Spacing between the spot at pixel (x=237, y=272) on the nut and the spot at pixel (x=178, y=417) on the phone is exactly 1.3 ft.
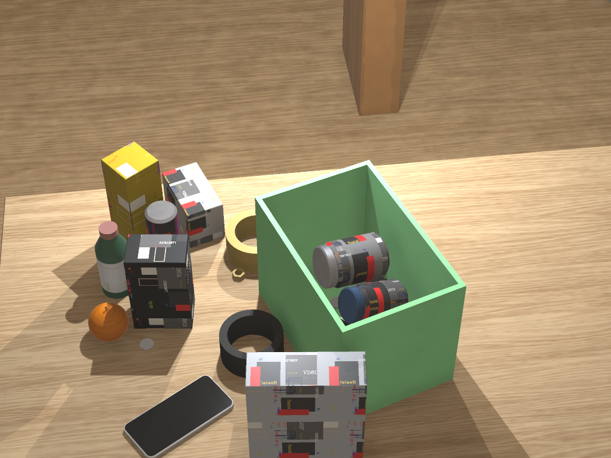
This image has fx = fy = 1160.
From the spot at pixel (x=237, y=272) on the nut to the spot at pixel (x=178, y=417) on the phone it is 1.3 ft.
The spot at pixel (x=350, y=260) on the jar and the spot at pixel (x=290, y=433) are 1.2 ft apart.
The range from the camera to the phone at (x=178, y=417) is 7.4 ft.
